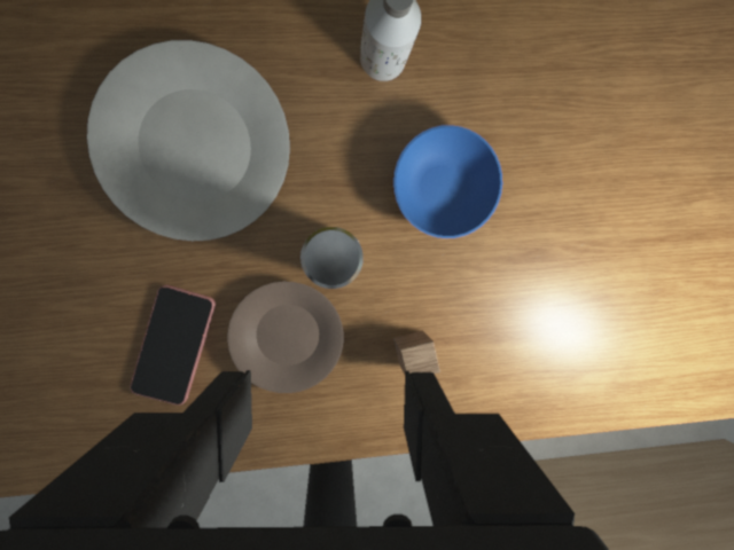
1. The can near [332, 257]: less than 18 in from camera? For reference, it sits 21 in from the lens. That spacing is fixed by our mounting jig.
No
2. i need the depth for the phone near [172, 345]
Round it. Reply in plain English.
27 in from the camera.
